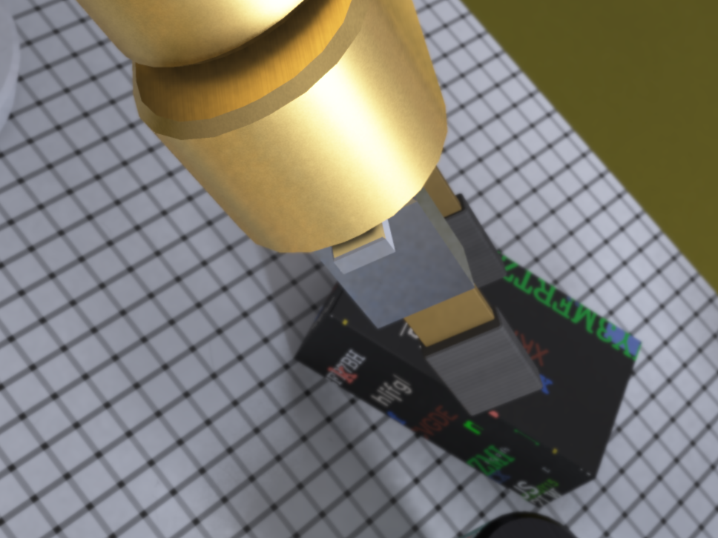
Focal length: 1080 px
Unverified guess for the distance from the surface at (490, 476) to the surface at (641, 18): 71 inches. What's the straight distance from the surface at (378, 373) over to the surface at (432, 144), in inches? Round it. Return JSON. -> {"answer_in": 14}
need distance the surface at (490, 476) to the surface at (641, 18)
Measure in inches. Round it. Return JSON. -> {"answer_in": 54}
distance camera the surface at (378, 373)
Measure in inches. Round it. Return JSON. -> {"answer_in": 22}
